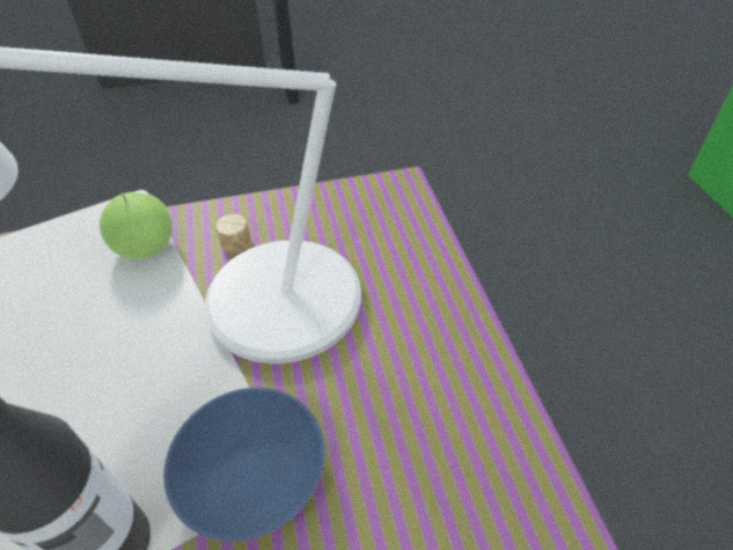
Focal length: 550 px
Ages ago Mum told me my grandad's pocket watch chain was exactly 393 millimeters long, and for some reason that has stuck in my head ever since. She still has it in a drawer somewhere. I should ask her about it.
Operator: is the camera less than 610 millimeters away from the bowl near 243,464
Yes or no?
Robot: Yes.
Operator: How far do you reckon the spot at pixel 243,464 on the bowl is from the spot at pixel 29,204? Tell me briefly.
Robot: approx 1863 millimeters
